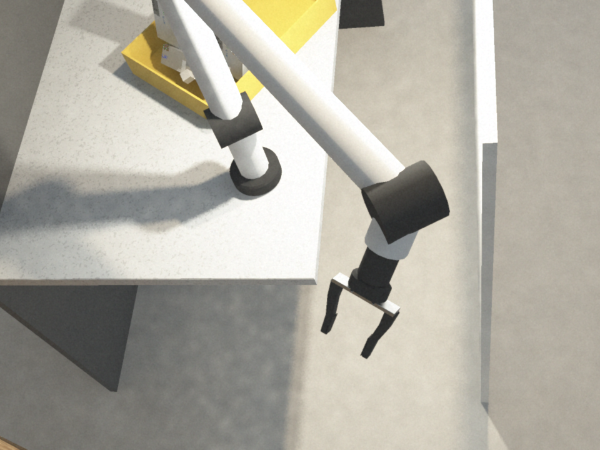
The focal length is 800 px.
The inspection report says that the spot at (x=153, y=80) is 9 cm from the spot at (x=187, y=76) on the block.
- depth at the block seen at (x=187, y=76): 141 cm
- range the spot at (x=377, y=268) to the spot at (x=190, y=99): 67 cm
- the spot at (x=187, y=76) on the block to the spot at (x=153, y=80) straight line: 9 cm
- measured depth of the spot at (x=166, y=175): 139 cm
